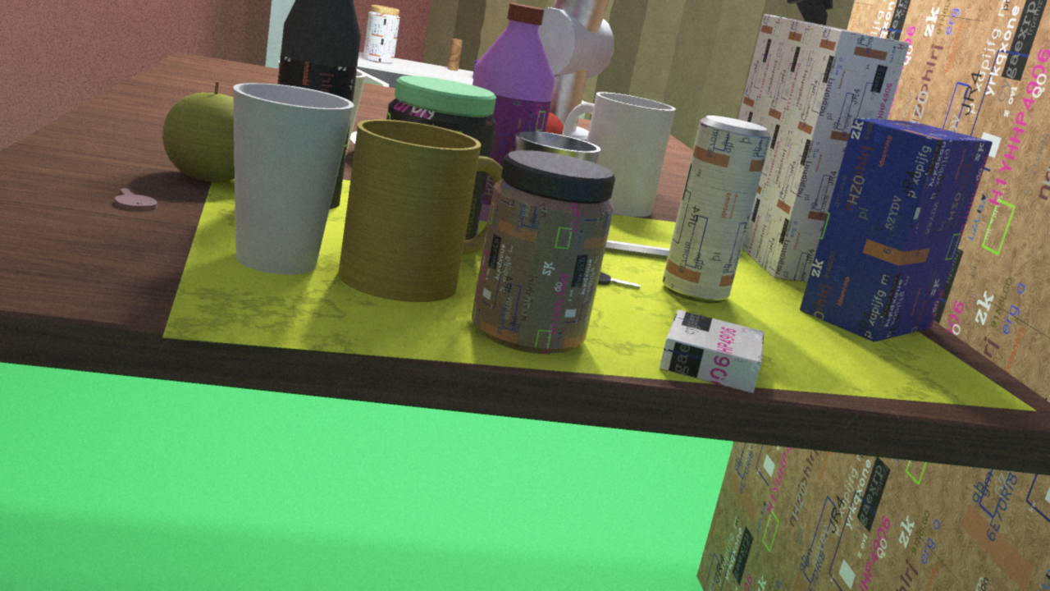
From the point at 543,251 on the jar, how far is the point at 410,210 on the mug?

100 mm

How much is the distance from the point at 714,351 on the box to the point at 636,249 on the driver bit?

262 mm

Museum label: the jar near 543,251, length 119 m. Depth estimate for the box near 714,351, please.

599 mm

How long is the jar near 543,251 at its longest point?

119 m can't be right. It looks like about 119 mm.

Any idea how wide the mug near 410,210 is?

78 mm

